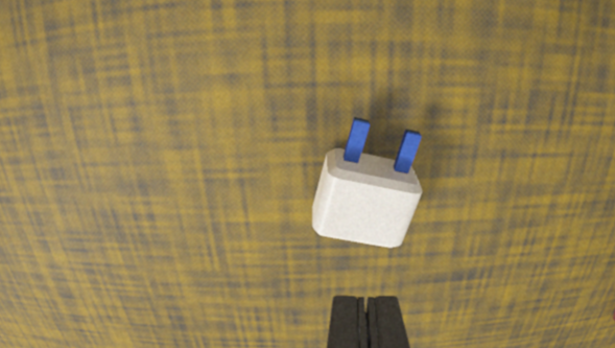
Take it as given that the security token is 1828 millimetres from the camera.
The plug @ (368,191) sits 172 millimetres from the camera.
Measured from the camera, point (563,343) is 259 millimetres away.
